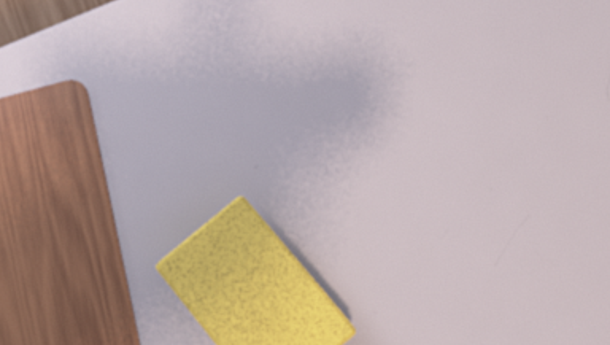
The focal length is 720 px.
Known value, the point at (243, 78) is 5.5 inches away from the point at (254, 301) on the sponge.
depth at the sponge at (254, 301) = 15.4 inches.
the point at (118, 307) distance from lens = 16.2 inches.
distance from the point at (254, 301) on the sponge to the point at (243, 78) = 5.5 inches.
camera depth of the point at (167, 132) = 17.3 inches.
